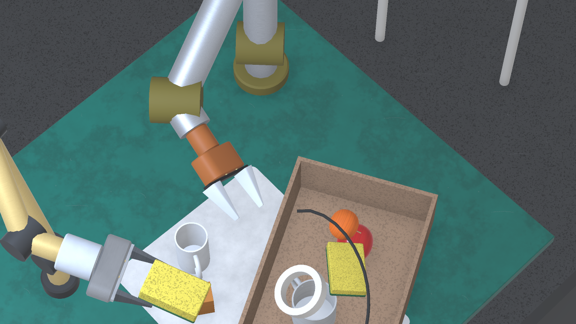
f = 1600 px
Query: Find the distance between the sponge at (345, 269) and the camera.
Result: It's 3.2 m away.
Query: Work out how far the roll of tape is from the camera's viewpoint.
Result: 3.2 m or so.
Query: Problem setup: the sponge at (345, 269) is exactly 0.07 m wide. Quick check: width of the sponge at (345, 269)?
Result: 0.07 m
